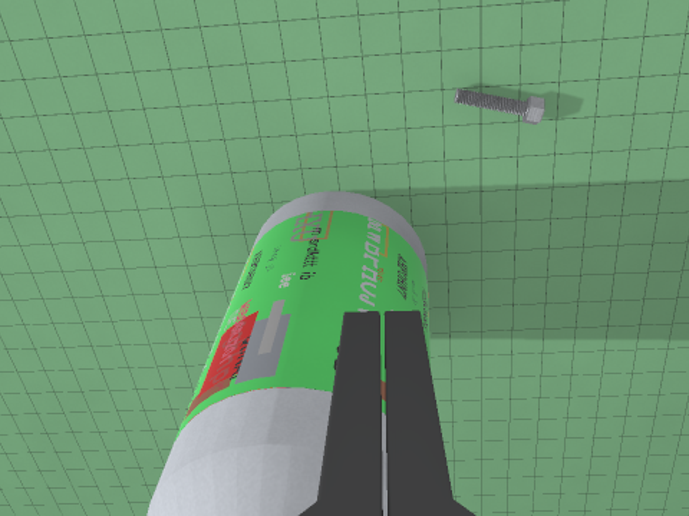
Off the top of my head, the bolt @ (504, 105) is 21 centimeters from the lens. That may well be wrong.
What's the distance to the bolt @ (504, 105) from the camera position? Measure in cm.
around 20.9 centimeters

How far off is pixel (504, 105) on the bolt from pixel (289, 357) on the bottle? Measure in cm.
around 10.9 centimeters

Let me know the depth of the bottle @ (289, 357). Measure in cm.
around 16 centimeters

